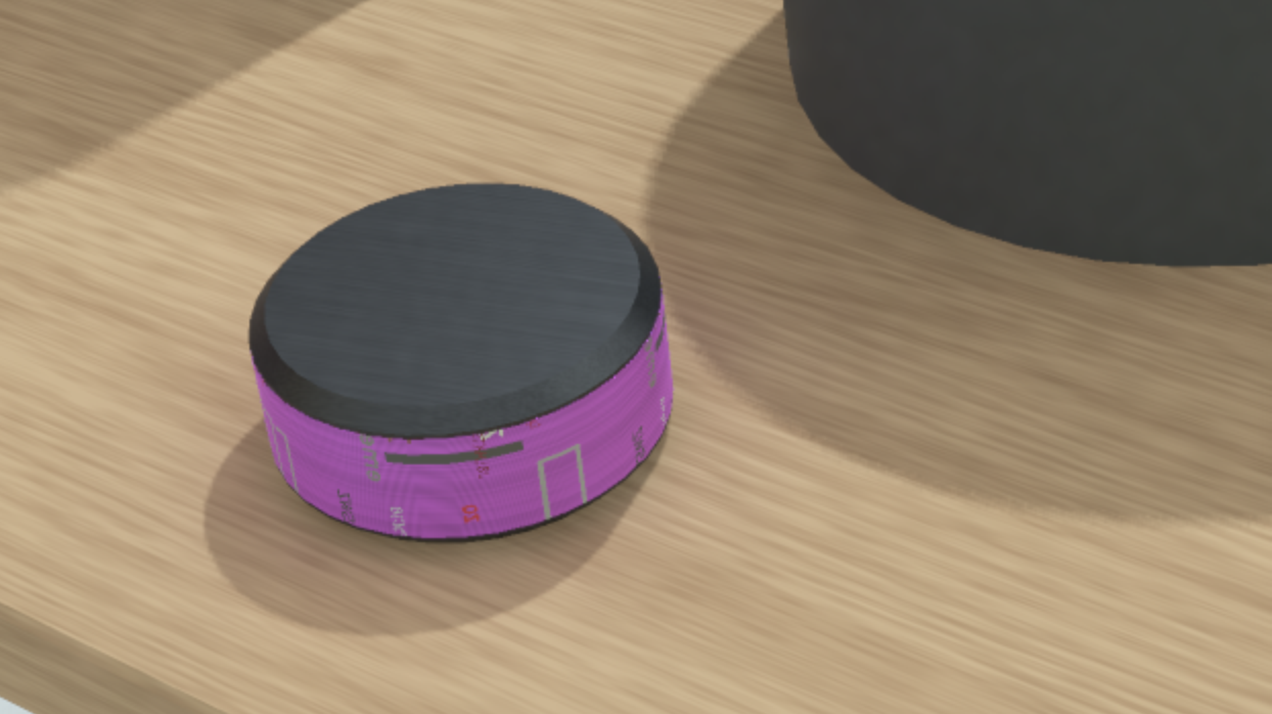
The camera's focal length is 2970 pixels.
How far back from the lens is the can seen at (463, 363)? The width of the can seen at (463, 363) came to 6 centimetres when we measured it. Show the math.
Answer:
Real size = 6.0 cm (as stated)
Opposite edges: (260, 392), (665, 334)
Apparent size = sqrt((665 - 260)^2 + (392 - 334)^2) = 409 px
Distance from the camera = focal length * real size / apparent size = 2970 * 6.0 / 409 = 43.6 cm
